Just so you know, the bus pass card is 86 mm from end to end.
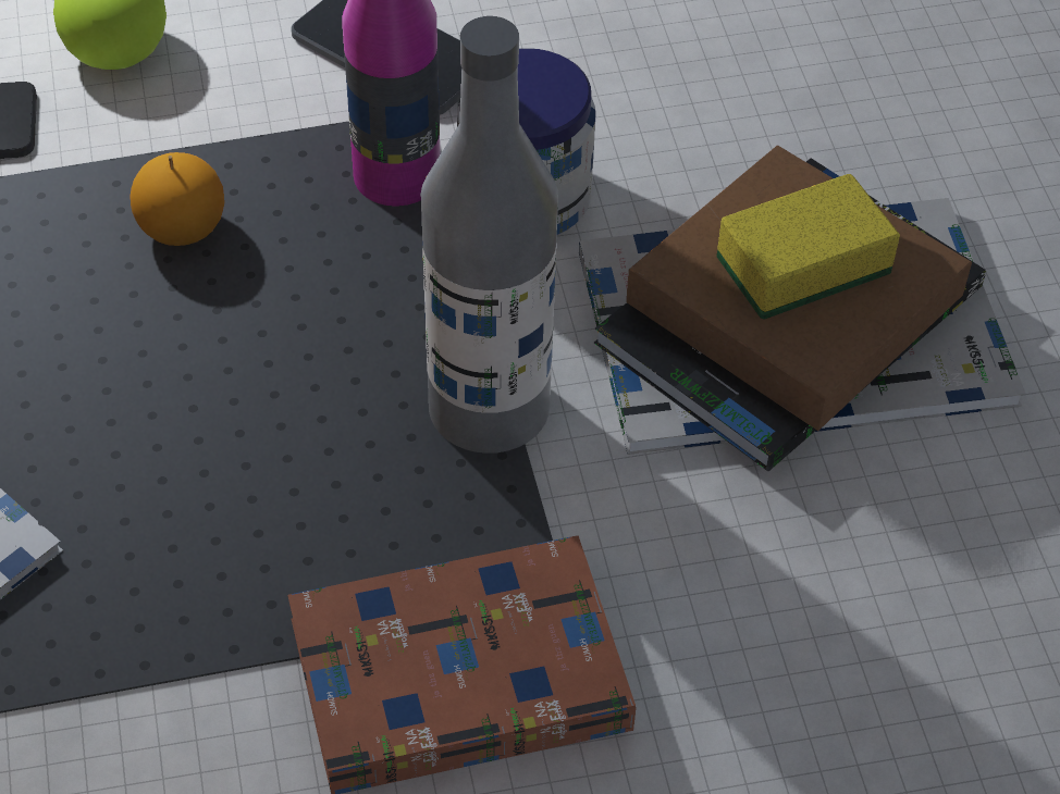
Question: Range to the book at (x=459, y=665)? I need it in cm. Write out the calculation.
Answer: True size ≈ 17.2 cm
Opposite edges: (309, 695), (609, 630)
Size in the image = √((609 - 309)² + (695 - 630)²) = 307 px
Focal length ≈ 2060 px
Depth = focal length × true size / size in the image = 2060 × 17.2 / 307 = 115.4 cm
